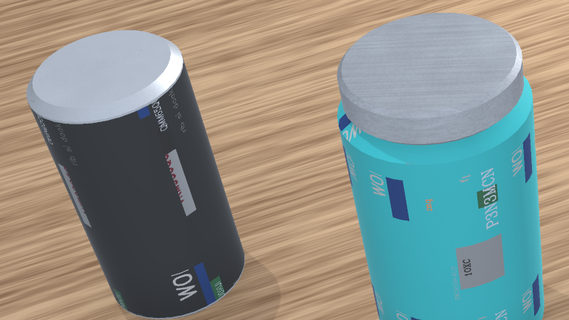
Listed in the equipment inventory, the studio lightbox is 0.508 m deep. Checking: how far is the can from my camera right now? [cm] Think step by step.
Actual size ≈ 13.3 cm
Endpoints: (86, 37), (206, 308)
Size in pixels = √((206 − 86)² + (308 − 37)²) = 296 px
Focal length ≈ 1080 px
Distance from the camera = focal length × actual size / size in pixels = 1080 × 13.3 / 296 = 48.5 cm
